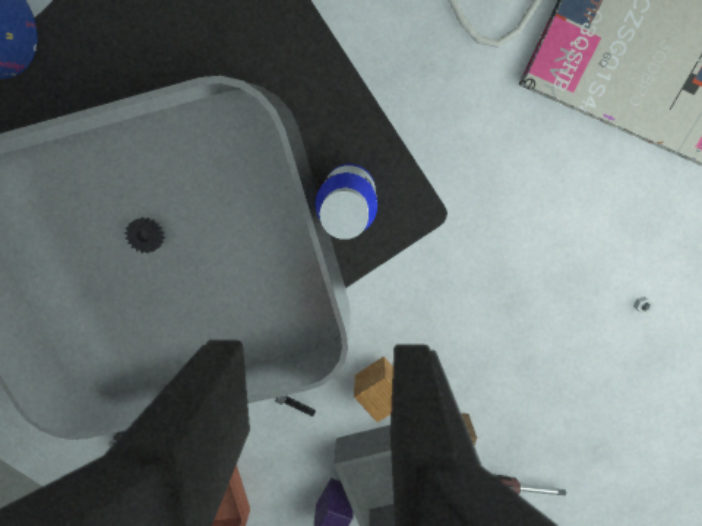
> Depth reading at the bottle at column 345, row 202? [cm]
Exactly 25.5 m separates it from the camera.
About 25.5 centimeters, going by the photo. Is 25.5 m a typo?
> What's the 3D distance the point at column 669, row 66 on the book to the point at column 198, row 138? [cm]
Around 36.5 centimeters.
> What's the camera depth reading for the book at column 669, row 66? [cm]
The depth is 30.4 centimeters.
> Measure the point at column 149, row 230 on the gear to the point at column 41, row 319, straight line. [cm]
Around 14.7 centimeters, point to point.
